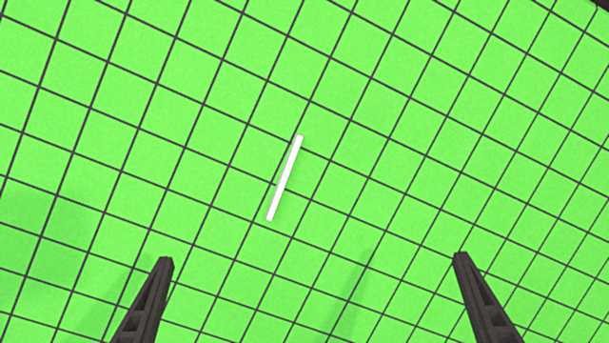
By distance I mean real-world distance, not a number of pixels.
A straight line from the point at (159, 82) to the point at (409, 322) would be 15 cm long.
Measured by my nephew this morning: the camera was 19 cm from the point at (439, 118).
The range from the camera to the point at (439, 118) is 19 cm.
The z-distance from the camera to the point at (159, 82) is 17 cm.
